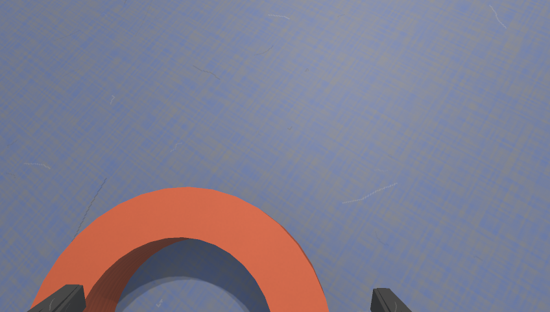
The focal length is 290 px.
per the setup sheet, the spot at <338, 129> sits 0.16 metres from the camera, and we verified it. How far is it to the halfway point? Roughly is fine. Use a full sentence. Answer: That comes to 0.08 metres.
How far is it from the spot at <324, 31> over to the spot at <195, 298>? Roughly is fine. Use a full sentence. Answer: The segment joining the spot at <324, 31> and the spot at <195, 298> has a length of 0.17 metres.
